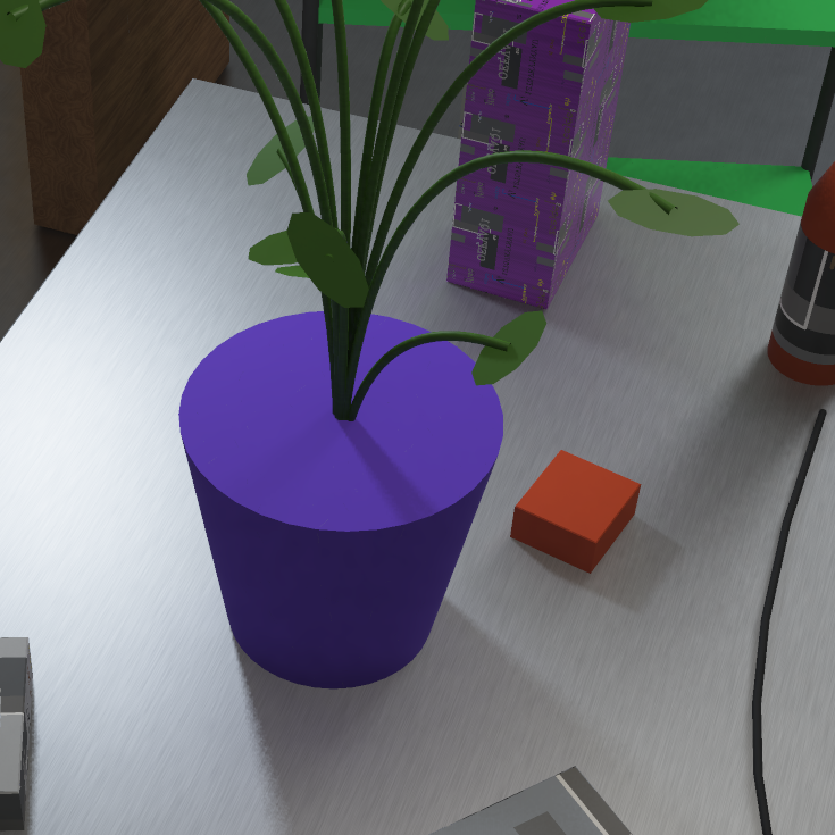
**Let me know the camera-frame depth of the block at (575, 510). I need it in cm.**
About 94.2 centimetres

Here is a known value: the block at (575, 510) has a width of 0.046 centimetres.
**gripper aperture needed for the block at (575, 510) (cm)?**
That 0.046 centimetres doesn't fit this picture. I'd estimate 4.8 centimetres.

